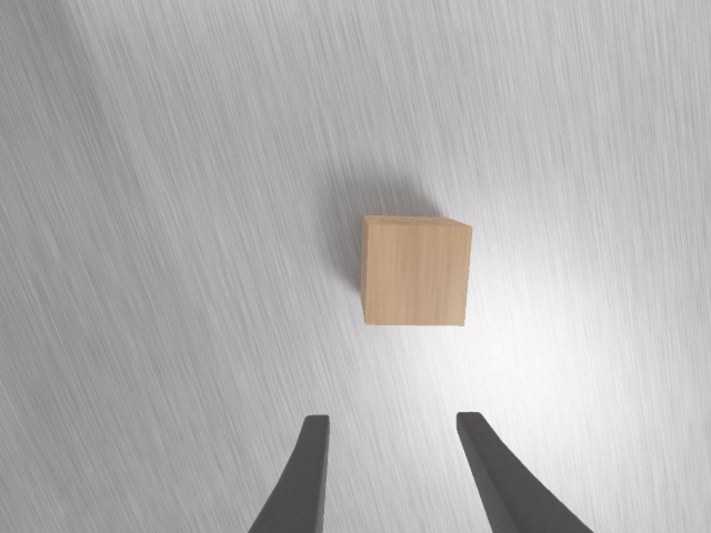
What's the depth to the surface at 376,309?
8 in or so.
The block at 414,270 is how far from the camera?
That's 7.9 in.
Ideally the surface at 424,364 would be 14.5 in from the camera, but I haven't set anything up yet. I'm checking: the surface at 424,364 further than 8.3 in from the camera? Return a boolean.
true
